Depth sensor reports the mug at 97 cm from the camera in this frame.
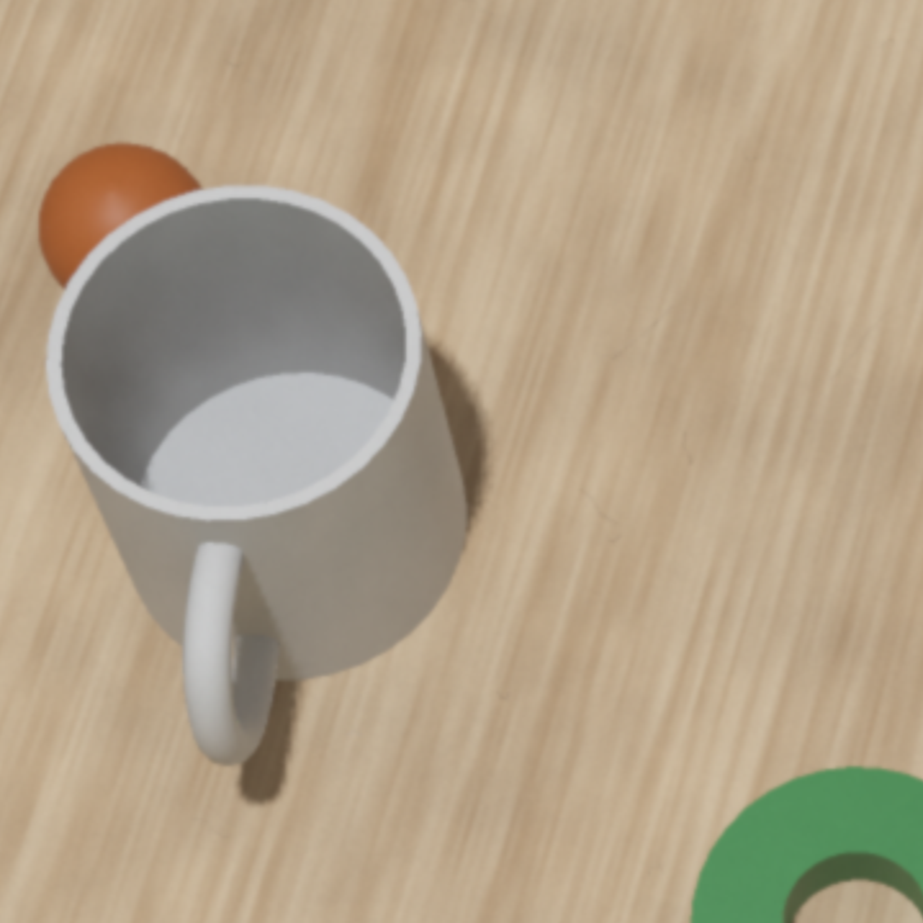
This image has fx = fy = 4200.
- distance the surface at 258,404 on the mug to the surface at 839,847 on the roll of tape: 17.8 cm
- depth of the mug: 97 cm
